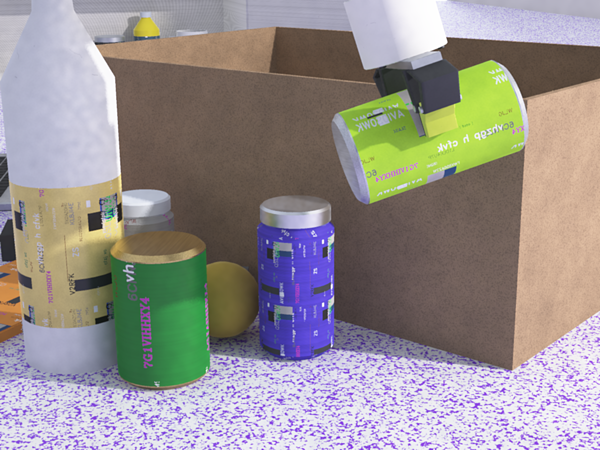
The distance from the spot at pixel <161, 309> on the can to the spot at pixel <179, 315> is 1.5 centimetres.
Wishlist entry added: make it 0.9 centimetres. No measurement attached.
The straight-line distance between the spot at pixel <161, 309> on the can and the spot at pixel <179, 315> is 1.5 centimetres.
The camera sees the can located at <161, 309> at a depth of 73.7 centimetres.
